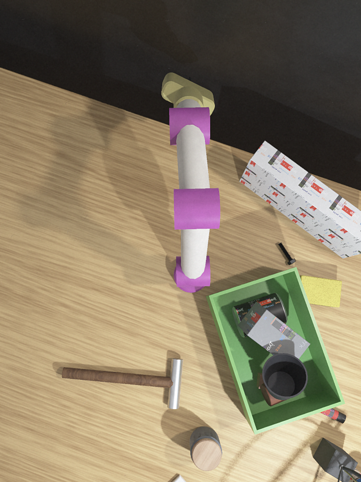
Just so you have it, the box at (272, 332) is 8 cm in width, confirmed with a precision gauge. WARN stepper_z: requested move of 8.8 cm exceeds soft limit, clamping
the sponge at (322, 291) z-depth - 130 cm
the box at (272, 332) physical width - 8 cm
